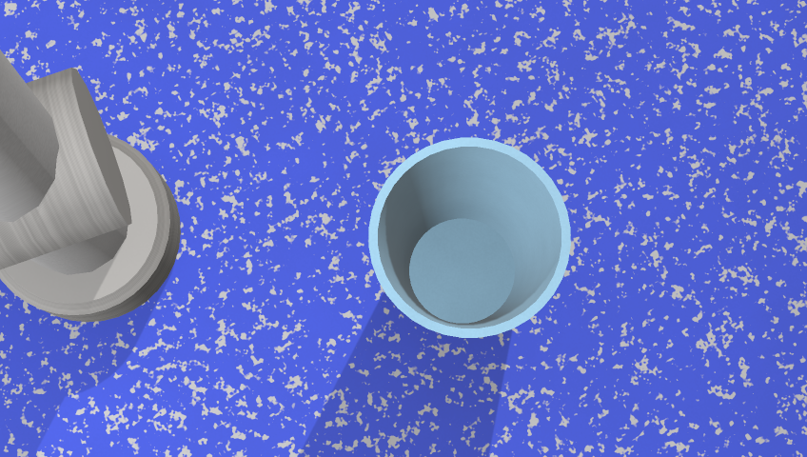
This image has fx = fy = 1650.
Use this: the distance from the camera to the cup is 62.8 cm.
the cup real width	6.6 cm
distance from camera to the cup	62.8 cm
